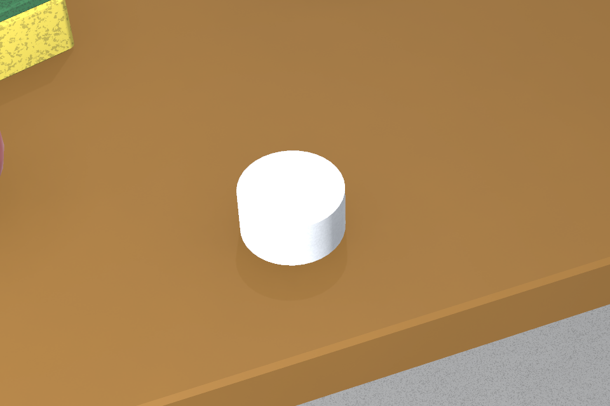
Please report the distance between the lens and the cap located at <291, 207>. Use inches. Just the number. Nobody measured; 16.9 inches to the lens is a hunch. 19.4
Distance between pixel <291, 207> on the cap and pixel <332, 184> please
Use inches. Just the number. 0.8
